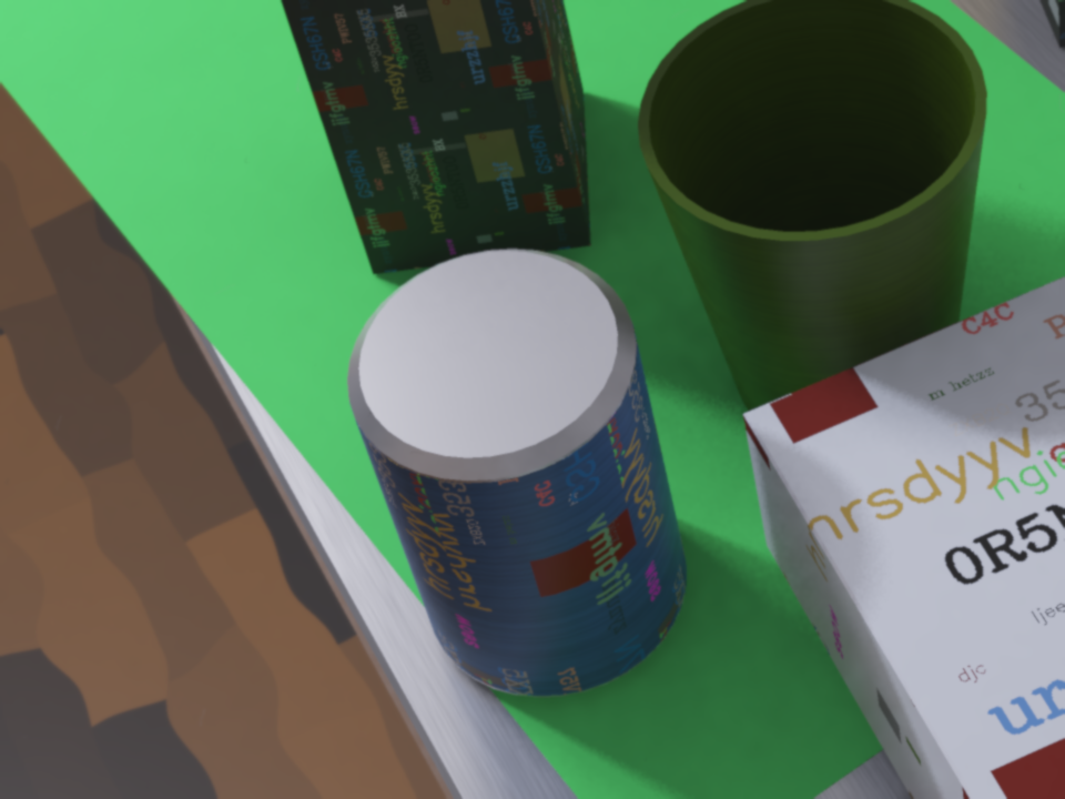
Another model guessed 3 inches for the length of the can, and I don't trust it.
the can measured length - 5 inches
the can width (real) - 3 inches
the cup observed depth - 30 inches
